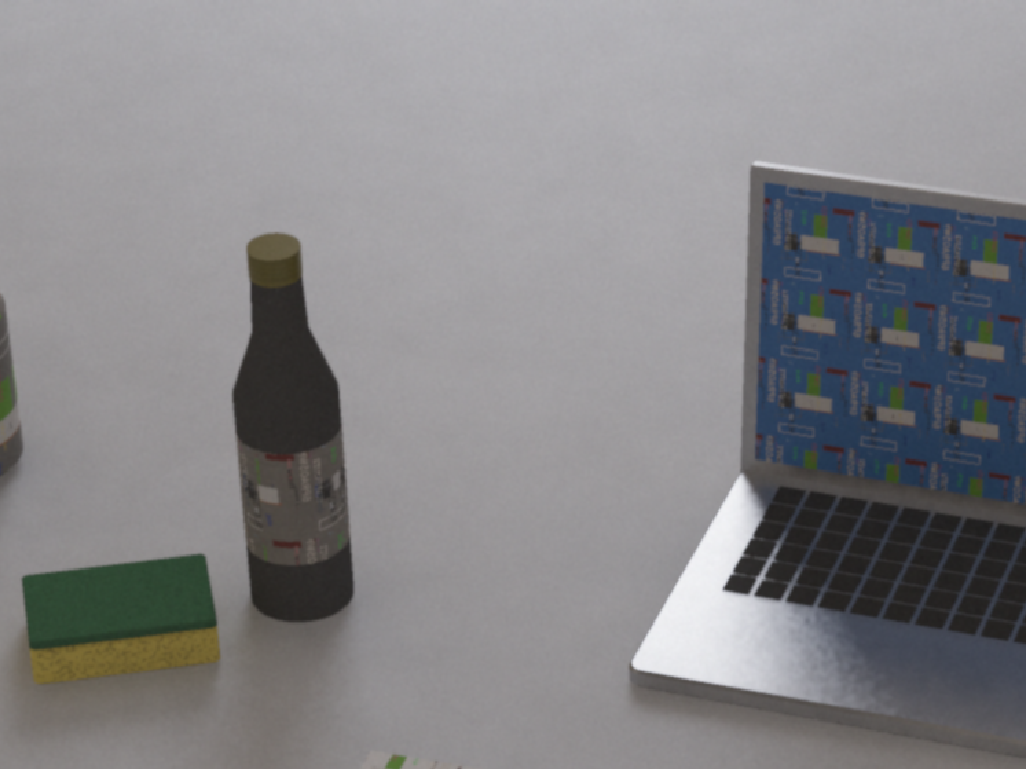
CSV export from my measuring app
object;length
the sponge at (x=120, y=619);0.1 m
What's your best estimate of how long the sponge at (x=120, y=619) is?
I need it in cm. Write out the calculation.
Real span = 10.0 cm (from the question)
Answer: 10.0 cm
